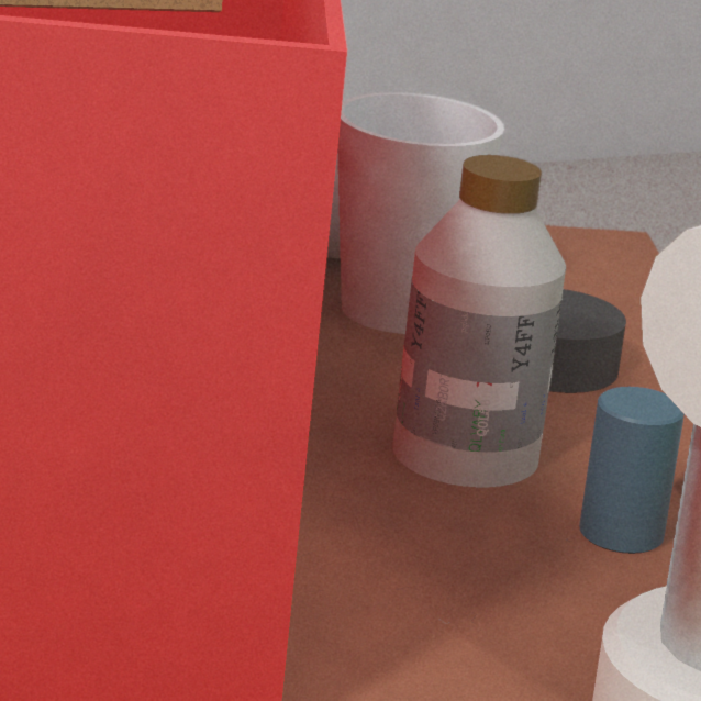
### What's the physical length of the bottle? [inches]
5

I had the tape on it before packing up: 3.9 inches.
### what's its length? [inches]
3.9

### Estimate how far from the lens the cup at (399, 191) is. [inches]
30.4

